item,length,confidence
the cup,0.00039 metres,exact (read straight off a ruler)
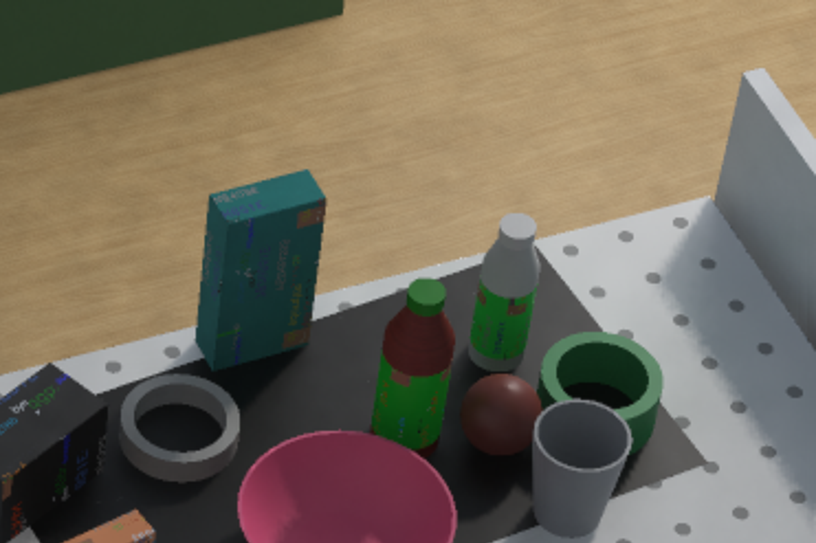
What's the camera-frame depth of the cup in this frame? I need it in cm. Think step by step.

0.00039 metres can't be right, so I'll go by the picture.
Actual span ≈ 10.8 cm
Edges: (582, 401), (582, 535)
Span in pixels = 535 − 401 = 134 px
Focal length ≈ 4170 px
Depth = focal length × actual span / span in pixels = 4170 × 10.8 / 134 = 336.1 cm
